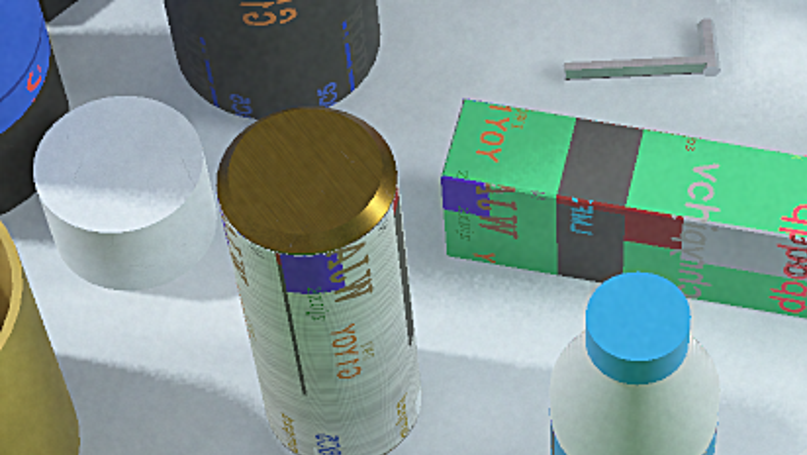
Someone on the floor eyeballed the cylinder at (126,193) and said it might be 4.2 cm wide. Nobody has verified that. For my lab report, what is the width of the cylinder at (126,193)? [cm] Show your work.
Depth ≈ 80.4 cm
Opposite edges: (47, 219), (205, 167)
Apparent size = sqrt((205 - 47)^2 + (219 - 167)^2) = 166 px
Focal length ≈ 2360 px
True size = depth * apparent size / focal length = 80.4 * 166 / 2360 = 5.7 cm
